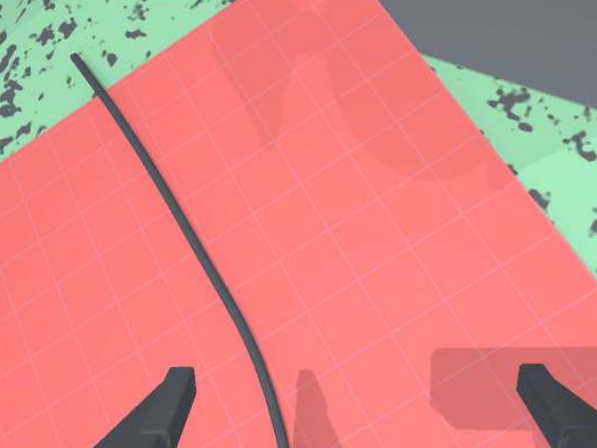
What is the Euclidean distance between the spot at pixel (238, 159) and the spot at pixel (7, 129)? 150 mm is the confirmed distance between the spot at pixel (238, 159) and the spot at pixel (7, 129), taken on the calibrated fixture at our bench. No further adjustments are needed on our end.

150 mm

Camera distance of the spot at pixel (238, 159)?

244 mm

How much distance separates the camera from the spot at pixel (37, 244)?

265 mm

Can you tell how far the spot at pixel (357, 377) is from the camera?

204 mm

